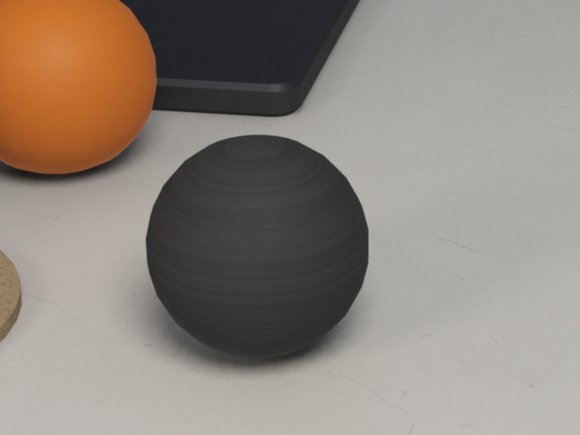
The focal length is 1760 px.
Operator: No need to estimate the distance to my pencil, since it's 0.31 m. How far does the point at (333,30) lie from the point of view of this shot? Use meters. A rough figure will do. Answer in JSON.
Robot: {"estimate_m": 0.65}
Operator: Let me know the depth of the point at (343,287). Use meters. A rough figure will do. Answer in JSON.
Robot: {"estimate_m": 0.43}
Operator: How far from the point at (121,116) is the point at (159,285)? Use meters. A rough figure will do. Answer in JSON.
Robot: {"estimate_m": 0.12}
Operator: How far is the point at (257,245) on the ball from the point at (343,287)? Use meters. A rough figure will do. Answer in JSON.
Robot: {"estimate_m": 0.03}
